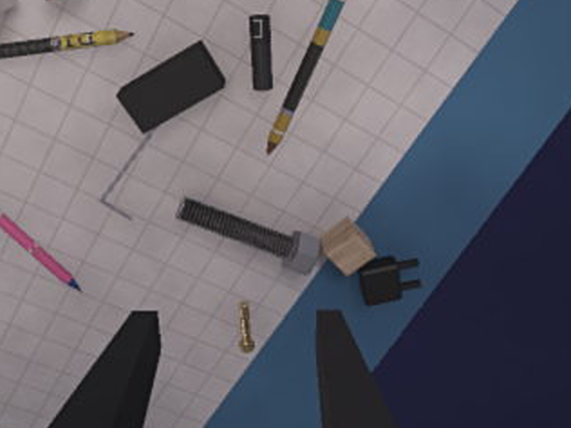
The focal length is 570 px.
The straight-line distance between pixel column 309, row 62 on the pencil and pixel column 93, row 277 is 9.9 inches.
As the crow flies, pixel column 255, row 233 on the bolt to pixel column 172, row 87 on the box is 5.1 inches.
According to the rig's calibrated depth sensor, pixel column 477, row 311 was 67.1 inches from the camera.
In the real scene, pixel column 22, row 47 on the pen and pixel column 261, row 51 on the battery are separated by 6.6 inches, point to point.
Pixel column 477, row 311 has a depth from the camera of 67.1 inches.
